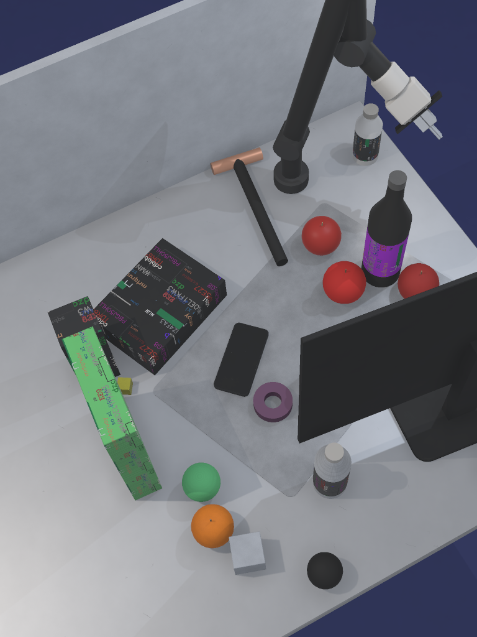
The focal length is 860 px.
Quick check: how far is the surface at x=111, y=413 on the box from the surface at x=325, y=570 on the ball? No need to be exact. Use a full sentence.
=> The direct distance between the surface at x=111, y=413 on the box and the surface at x=325, y=570 on the ball works out to 43 cm.
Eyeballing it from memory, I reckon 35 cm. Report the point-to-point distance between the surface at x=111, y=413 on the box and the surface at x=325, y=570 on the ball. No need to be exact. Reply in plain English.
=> Straight-line distance, the surface at x=111, y=413 on the box to the surface at x=325, y=570 on the ball: 43 cm.
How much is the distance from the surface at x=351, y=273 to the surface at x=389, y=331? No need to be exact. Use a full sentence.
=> The distance from the surface at x=351, y=273 to the surface at x=389, y=331 is 46 cm.
